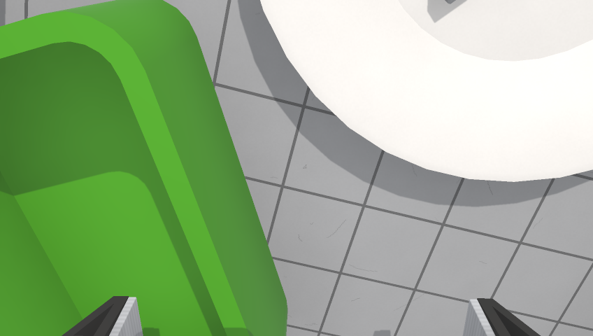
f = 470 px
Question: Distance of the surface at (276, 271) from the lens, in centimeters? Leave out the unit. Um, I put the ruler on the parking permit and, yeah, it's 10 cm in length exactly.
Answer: 20.5

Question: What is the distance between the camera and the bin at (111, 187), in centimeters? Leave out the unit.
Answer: 18.8

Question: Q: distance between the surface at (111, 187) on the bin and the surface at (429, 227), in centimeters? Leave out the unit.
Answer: 13

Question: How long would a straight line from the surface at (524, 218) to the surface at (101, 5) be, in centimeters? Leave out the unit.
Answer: 17.2

